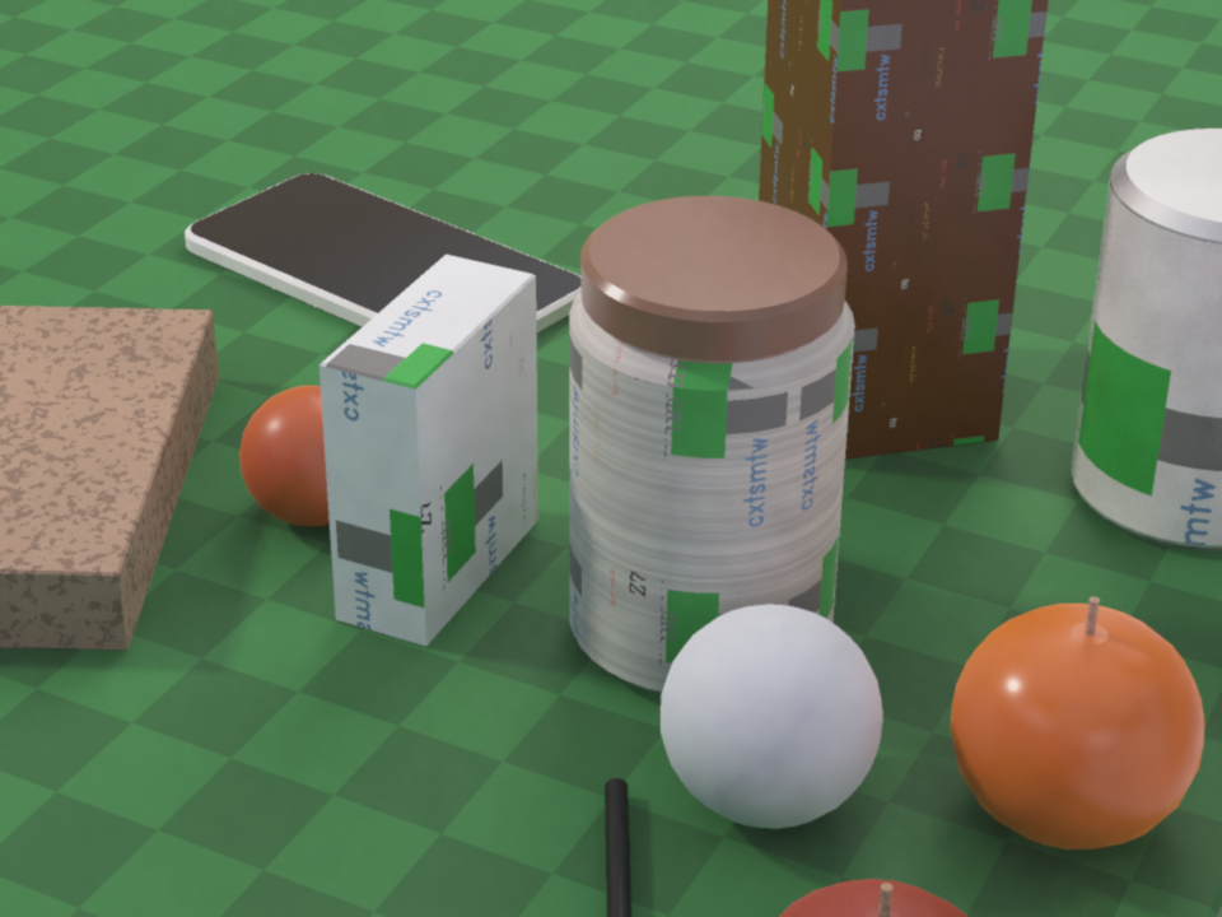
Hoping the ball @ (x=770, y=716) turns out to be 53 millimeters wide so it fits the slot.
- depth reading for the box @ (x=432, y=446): 643 millimeters
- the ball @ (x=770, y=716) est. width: 55 millimeters
